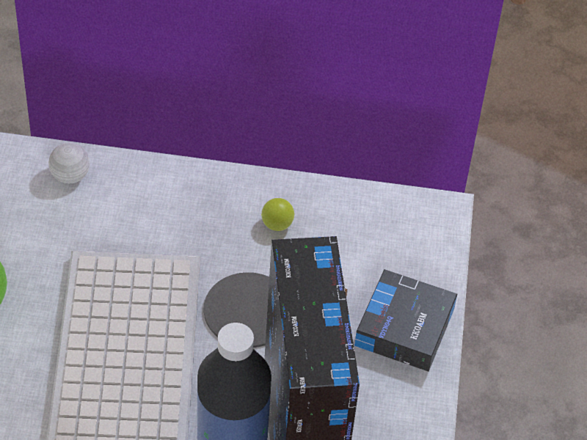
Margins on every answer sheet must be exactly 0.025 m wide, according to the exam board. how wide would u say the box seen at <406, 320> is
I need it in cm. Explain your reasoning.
Distance from the camera ~ 157.2 cm
Edges: (368, 306), (444, 333)
Size in the image = sqrt((444 - 368)**2 + (333 - 306)**2) = 81 px
Focal length ~ 1610 px
Actual size = distance from the camera * size in the image / focal length = 157.2 * 81 / 1610 = 7.9 cm
